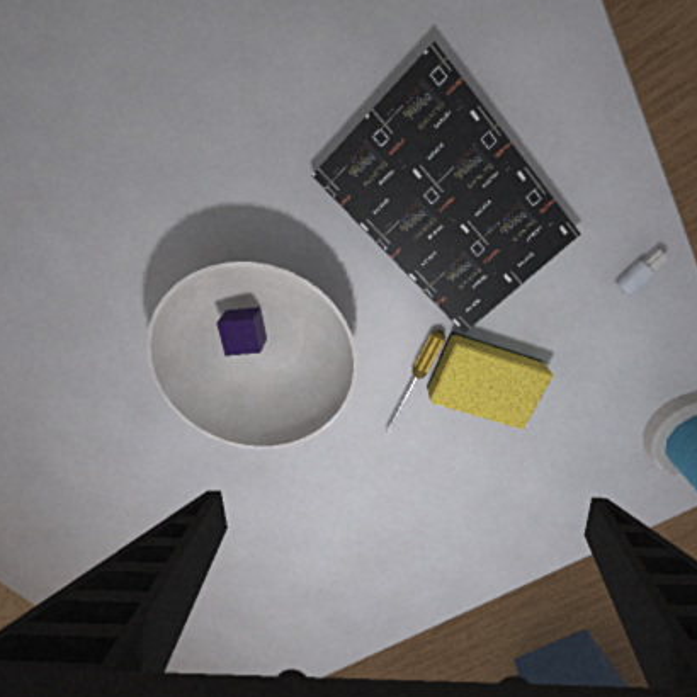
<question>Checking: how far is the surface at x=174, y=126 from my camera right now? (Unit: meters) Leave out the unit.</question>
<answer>0.377</answer>
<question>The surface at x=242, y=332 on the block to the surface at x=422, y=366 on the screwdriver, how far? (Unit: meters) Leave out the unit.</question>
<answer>0.157</answer>
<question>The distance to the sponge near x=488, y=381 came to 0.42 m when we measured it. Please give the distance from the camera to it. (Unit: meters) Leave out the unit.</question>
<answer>0.42</answer>
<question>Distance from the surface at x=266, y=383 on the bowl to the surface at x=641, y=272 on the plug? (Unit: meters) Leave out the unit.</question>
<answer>0.34</answer>
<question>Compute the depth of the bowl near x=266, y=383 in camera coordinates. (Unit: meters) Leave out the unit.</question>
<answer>0.455</answer>
